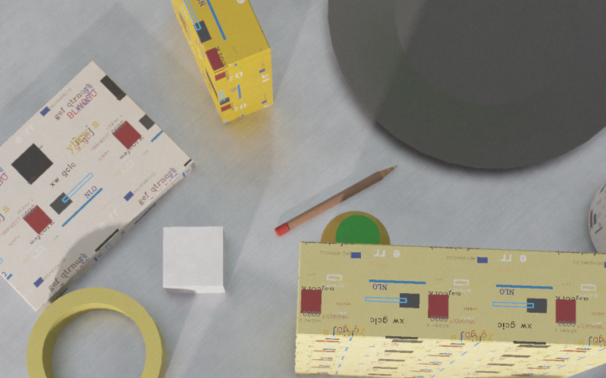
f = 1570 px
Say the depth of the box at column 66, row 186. ~1.194 metres
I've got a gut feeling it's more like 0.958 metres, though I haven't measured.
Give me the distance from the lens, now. ~1.194 metres
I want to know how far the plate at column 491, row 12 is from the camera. ~1.242 metres
